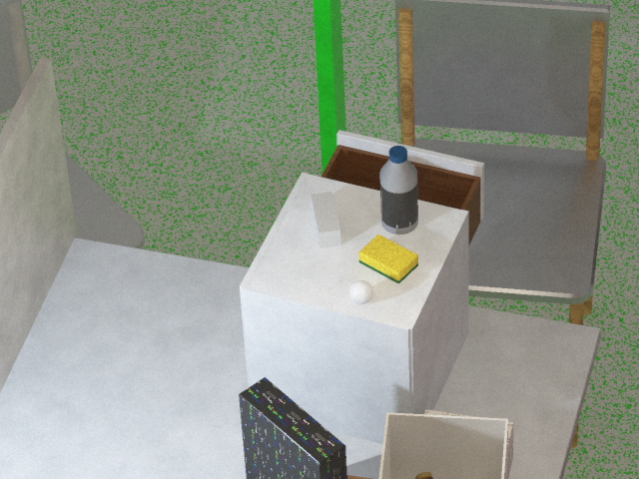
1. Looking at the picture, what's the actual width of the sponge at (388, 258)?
roughly 0.06 m
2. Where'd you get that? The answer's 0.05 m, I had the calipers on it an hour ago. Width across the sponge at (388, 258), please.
0.05 m, going by the figure you gave.
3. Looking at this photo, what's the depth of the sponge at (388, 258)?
3.76 m from the camera.
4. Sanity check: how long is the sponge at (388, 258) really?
It's 0.07 m long.
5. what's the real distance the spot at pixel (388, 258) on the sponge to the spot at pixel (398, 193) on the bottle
0.1 m
